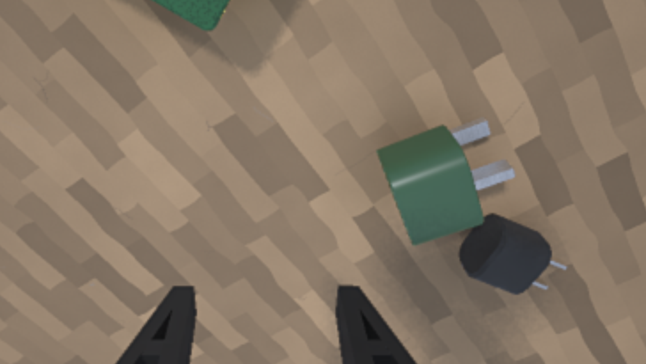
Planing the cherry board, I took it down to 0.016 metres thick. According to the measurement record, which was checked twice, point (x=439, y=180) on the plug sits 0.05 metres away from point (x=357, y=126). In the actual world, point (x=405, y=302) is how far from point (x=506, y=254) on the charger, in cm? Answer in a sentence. The straight-line distance between point (x=506, y=254) on the charger and point (x=405, y=302) is 7.3 centimetres.
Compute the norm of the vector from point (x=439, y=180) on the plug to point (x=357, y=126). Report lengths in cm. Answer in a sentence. The segment joining point (x=439, y=180) on the plug and point (x=357, y=126) has a length of 5 centimetres.
